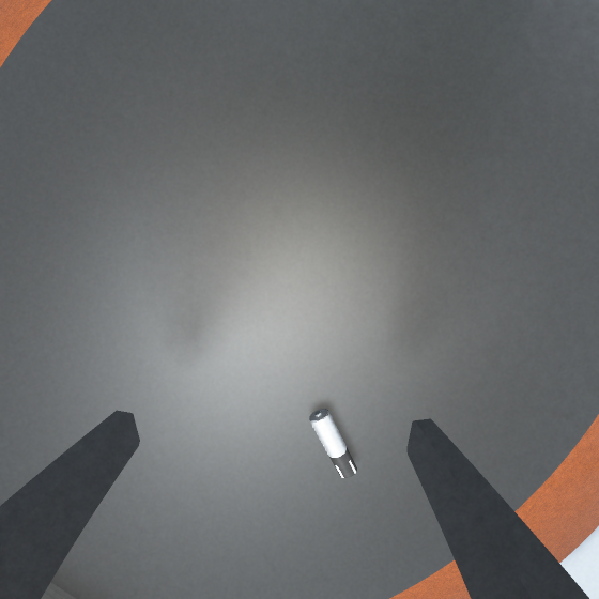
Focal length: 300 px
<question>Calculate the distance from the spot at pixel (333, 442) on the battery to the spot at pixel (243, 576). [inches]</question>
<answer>7.2</answer>
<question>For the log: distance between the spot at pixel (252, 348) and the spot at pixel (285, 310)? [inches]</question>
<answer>0.9</answer>
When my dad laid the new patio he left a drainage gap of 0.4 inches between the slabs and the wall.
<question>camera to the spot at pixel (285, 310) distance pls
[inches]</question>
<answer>5.3</answer>
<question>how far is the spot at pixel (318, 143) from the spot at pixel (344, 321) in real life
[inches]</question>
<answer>3.2</answer>
